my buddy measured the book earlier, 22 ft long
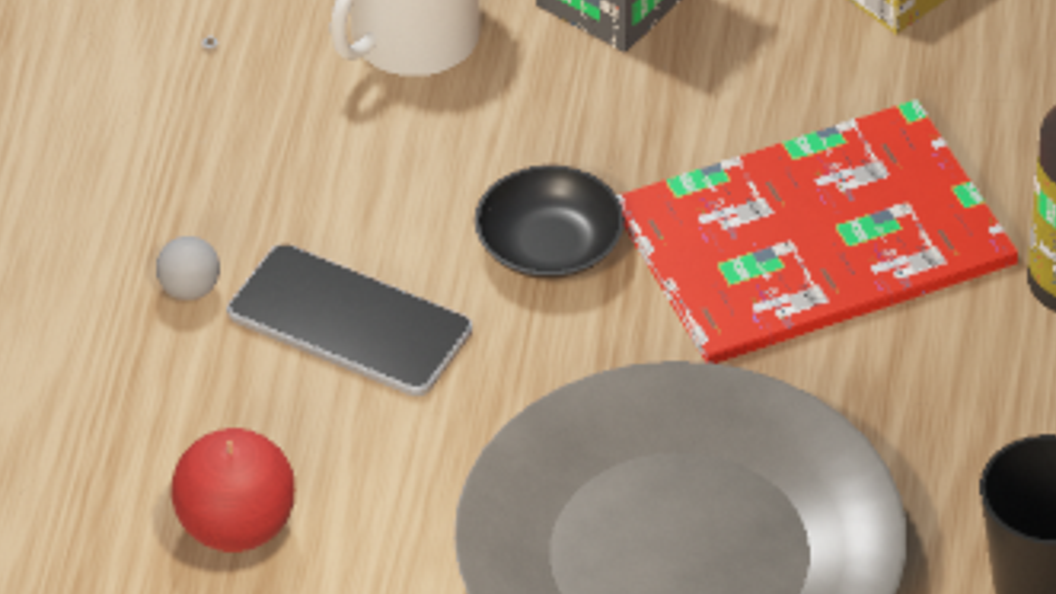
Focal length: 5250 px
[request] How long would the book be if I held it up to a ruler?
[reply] It looks closer to 0.7 ft, so I'd double-check that 22 ft.
